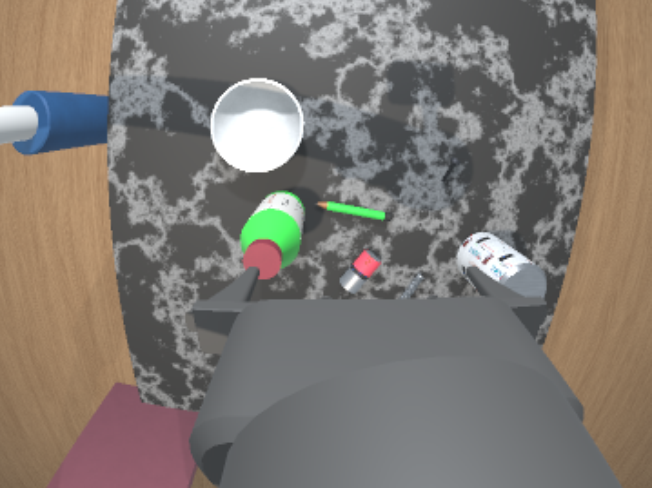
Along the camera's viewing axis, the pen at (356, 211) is 429 millimeters out.
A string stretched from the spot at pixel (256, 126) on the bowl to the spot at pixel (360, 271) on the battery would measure 206 millimeters.
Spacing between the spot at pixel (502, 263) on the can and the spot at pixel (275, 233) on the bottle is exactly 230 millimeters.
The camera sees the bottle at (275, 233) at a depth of 303 millimeters.
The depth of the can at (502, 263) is 353 millimeters.
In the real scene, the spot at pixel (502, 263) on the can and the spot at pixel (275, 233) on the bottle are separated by 230 millimeters, point to point.
